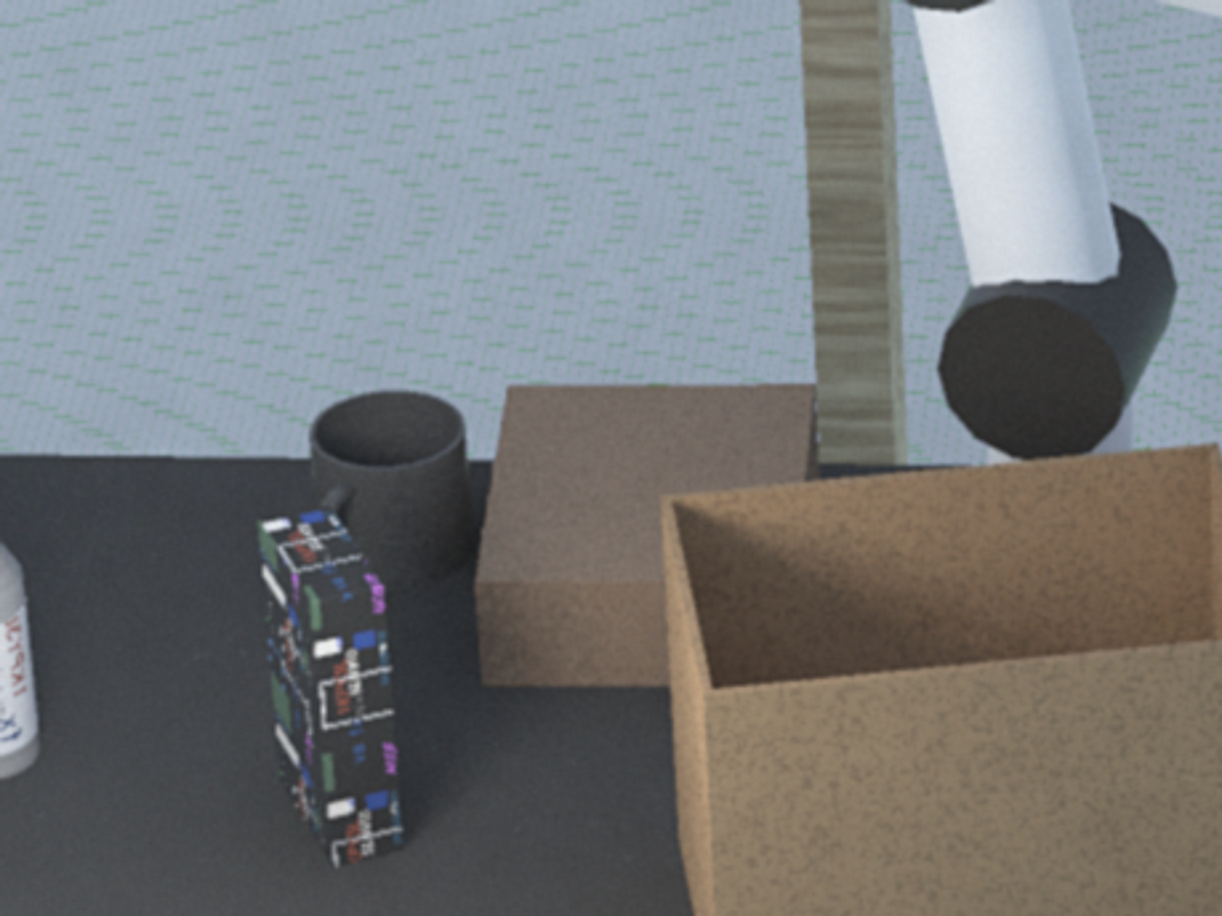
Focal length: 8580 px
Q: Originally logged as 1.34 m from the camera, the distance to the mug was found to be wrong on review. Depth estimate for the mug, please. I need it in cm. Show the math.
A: Physical size: about 9.0 cm
Opposite edges: (314, 496), (468, 483)
Apparent size = sqrt((468 - 314)^2 + (496 - 483)^2) = 155 px
Distance from the camera = focal length * physical size / apparent size = 8580 * 9.0 / 155 = 498.2 cm
